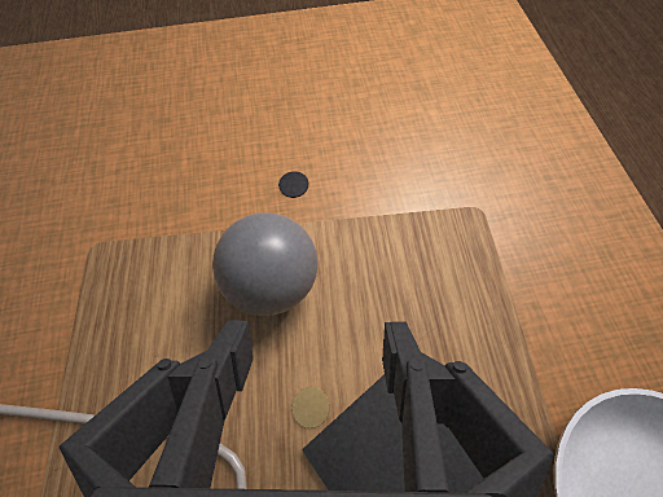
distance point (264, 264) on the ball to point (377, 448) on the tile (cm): 13.1
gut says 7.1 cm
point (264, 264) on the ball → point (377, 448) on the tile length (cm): 13.1
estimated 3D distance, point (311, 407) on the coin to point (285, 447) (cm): 2.8
